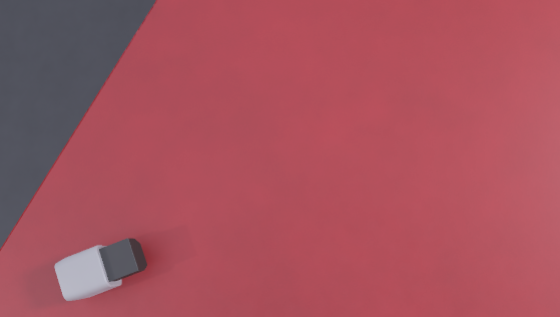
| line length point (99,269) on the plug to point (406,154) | 171 mm |
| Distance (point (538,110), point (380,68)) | 88 mm |
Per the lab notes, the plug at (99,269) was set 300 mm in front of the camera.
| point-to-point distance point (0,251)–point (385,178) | 223 mm |
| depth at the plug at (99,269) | 300 mm |
